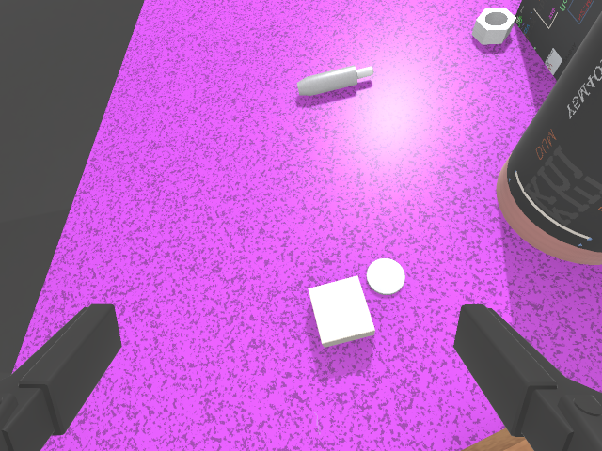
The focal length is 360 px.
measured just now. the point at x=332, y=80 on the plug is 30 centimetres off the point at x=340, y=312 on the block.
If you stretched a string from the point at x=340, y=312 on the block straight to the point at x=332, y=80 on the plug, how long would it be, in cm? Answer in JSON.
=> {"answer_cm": 30}
